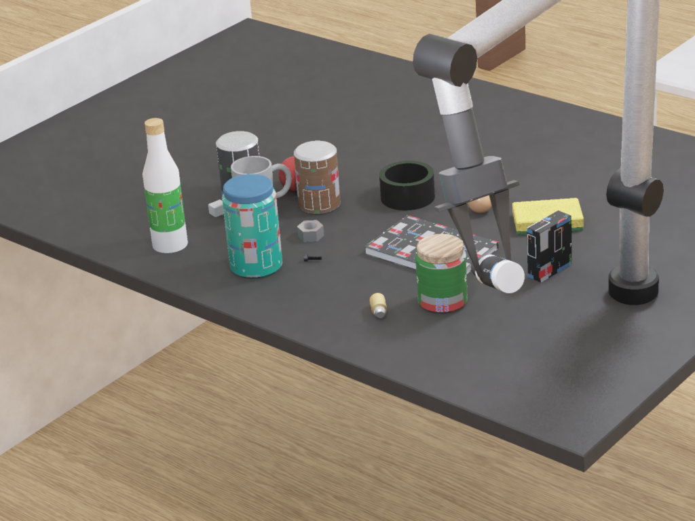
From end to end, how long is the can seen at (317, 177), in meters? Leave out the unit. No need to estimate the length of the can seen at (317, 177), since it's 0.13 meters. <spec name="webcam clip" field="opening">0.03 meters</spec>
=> 0.13
